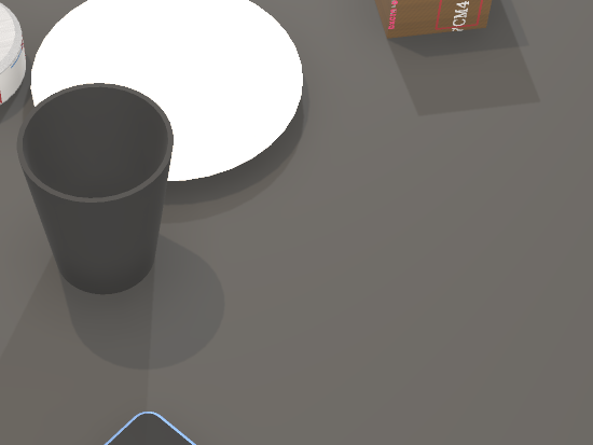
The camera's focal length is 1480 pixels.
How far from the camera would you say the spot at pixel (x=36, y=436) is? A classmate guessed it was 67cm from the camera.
80cm

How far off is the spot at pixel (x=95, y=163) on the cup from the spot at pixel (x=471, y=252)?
22.9cm

